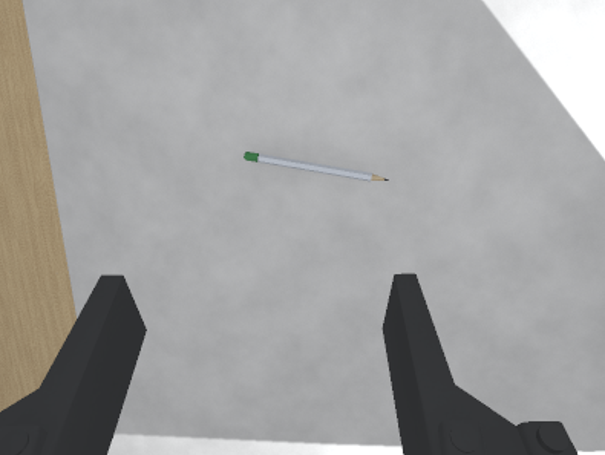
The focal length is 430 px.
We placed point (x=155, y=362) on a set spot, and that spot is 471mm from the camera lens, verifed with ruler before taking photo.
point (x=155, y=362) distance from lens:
471mm.
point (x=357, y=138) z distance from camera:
374mm.
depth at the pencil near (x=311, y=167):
379mm.
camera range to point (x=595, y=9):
321mm.
